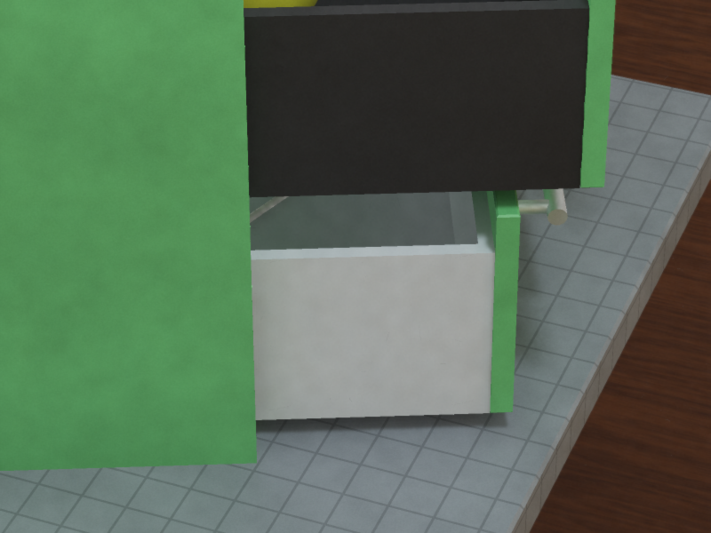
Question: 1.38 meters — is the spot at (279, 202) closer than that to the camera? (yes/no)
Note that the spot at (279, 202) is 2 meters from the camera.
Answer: No.

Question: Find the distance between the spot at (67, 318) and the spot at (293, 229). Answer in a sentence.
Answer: The vector from the spot at (67, 318) to the spot at (293, 229) has a length of 0.28 meters.

